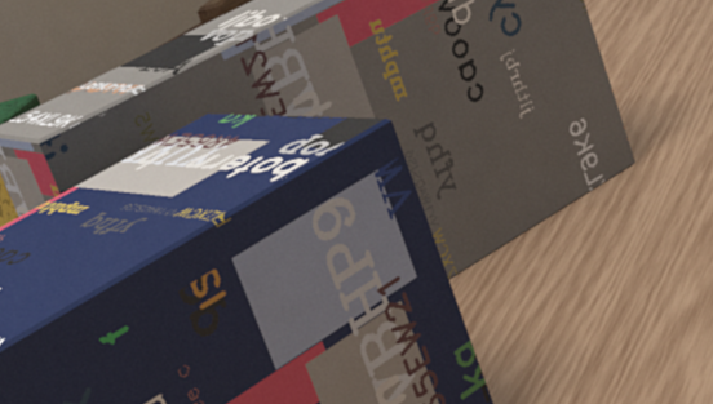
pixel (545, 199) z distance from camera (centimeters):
49.6
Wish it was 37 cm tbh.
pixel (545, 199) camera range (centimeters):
49.6
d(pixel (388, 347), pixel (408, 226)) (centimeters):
2.6
